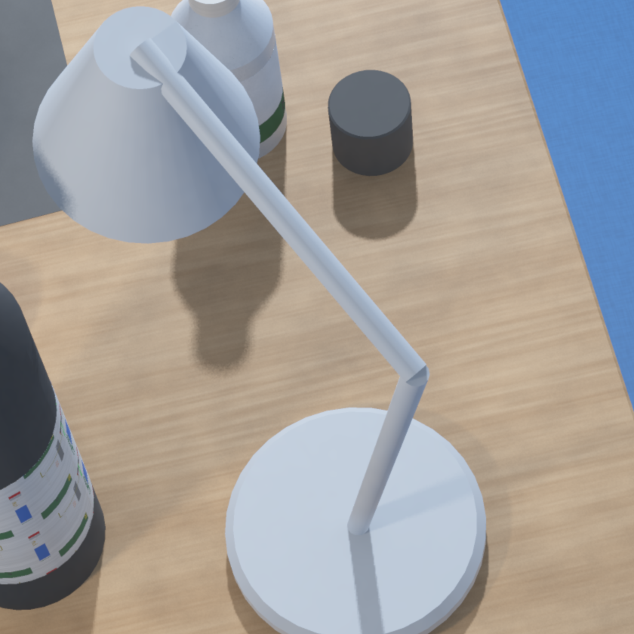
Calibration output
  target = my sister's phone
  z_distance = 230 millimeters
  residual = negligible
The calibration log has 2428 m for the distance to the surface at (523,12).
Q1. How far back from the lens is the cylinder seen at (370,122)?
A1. approximately 1265 millimeters

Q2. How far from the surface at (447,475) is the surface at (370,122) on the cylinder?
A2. approximately 223 millimeters

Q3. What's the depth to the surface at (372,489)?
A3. approximately 1076 millimeters

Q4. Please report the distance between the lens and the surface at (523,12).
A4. That 2428 m doesn't fit this picture. I'd estimate 2428 millimeters.

